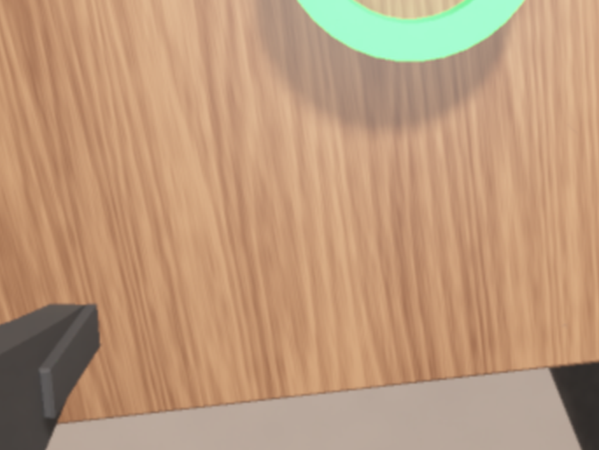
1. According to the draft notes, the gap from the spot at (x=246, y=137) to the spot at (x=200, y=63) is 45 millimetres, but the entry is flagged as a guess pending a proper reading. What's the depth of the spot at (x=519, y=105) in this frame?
385 millimetres.
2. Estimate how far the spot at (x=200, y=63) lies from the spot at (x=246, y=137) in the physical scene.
36 millimetres.
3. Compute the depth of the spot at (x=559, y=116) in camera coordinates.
385 millimetres.
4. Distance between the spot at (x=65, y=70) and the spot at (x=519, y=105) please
193 millimetres.
